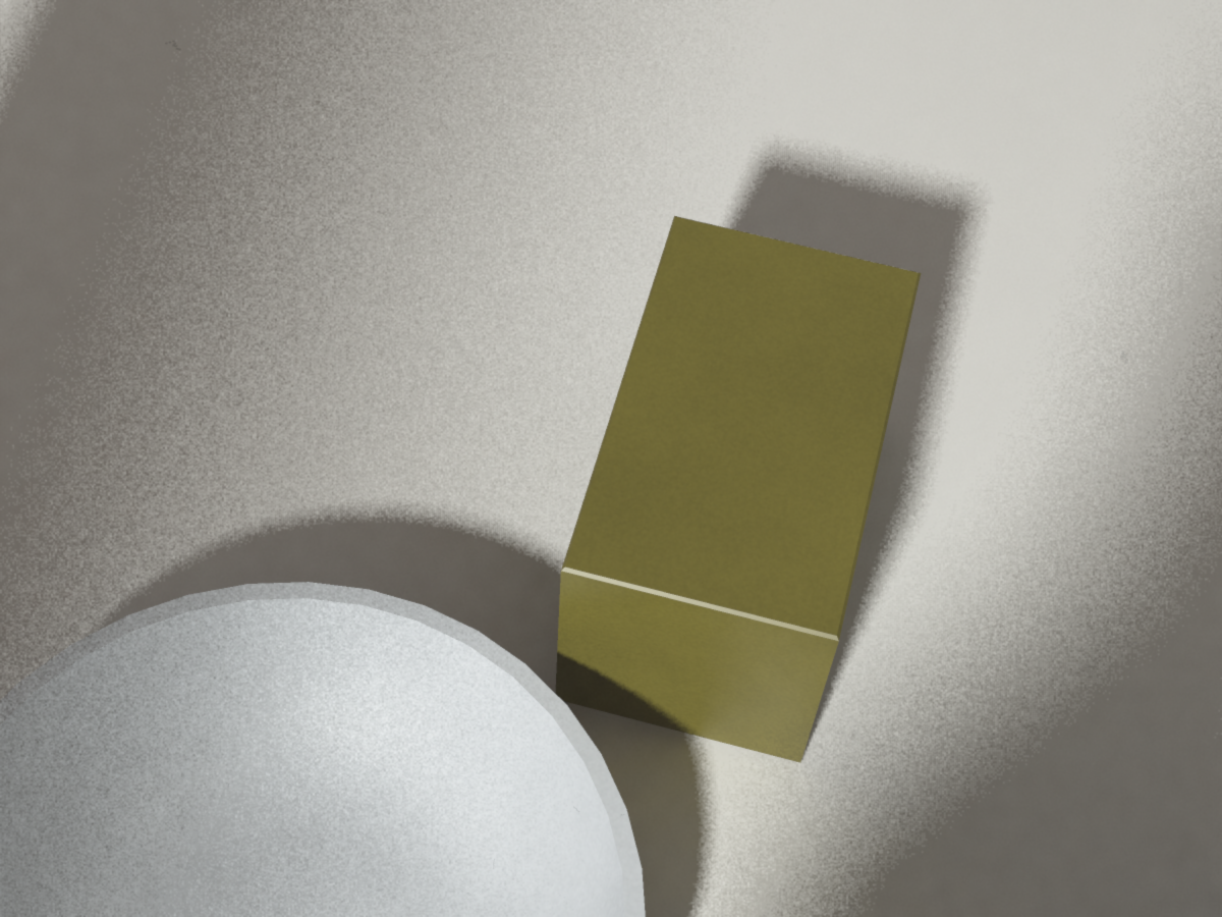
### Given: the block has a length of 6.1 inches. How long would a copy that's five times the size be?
Going by the figure you gave, it's 30.5 inches.

